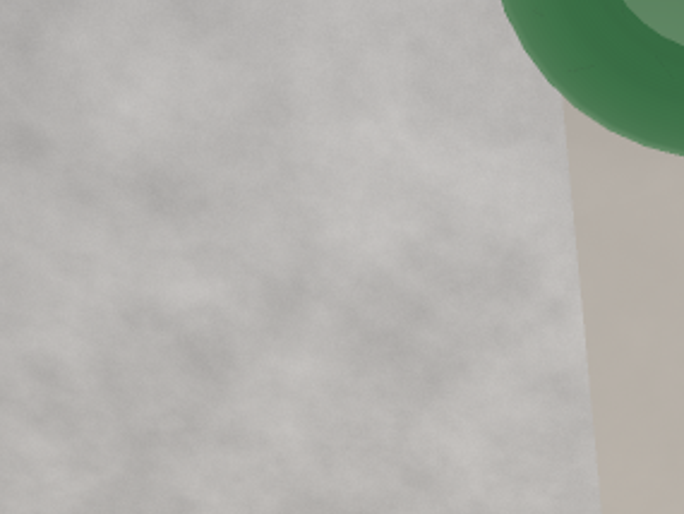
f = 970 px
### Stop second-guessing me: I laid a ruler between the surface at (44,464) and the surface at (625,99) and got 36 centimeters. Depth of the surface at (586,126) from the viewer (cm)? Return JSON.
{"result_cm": 38.4}

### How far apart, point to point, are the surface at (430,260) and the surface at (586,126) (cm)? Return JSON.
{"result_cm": 9.5}

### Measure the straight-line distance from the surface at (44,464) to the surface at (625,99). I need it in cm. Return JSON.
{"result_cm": 36}

